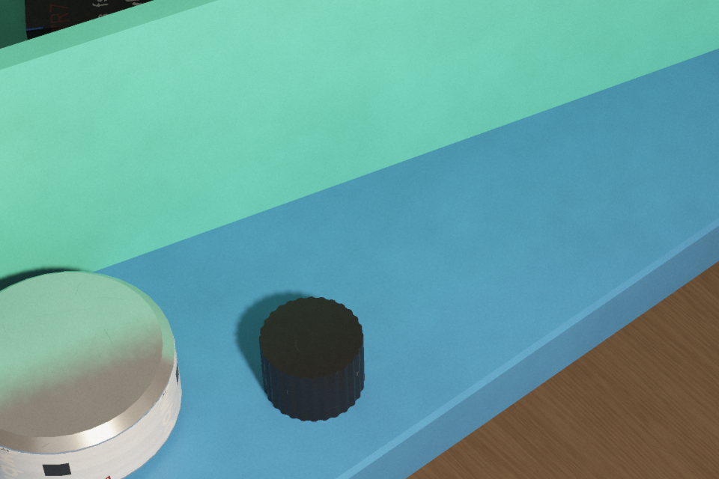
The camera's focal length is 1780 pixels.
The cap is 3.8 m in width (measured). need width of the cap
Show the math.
3.8 m can't be right, so I'll go by the picture.
Distance ≈ 66.4 cm
Edge pixels: (262, 364), (363, 354)
Apparent size = √((363 - 262)² + (364 - 354)²) = 101 px
Real size = distance · apparent size / focal length = 66.4 · 101 / 1780 = 3.8 cm
